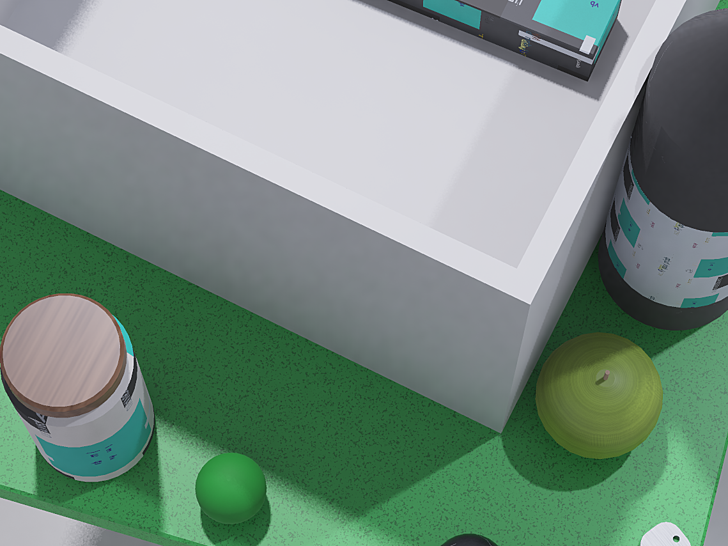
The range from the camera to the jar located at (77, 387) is 1015 mm.
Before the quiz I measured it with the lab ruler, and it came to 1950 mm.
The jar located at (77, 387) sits 1950 mm from the camera.
